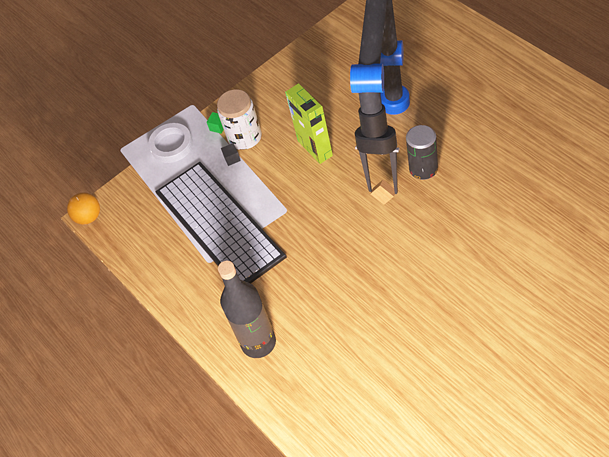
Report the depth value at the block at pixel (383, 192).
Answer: Looks like 1.98 metres.
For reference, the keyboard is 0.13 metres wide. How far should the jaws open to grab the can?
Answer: 0.06 metres
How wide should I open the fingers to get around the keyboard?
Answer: 0.13 metres wide.
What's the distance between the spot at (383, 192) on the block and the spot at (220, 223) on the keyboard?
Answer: I get 0.39 metres.
